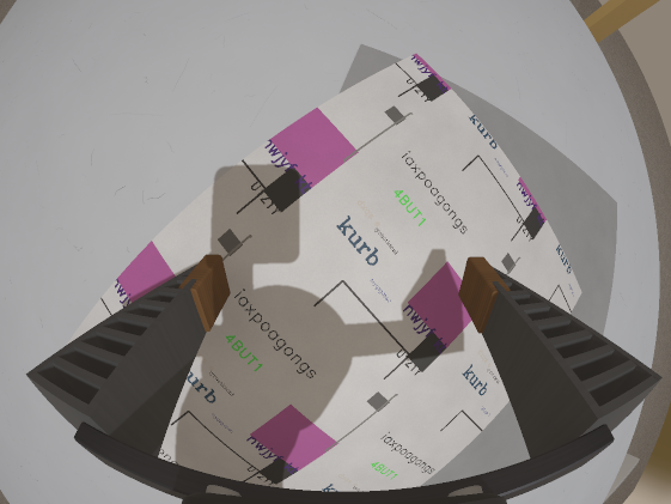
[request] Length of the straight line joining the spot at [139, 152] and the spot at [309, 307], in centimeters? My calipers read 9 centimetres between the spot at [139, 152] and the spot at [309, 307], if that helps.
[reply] 9 centimetres
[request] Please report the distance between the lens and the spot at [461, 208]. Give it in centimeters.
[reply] 10.1 centimetres
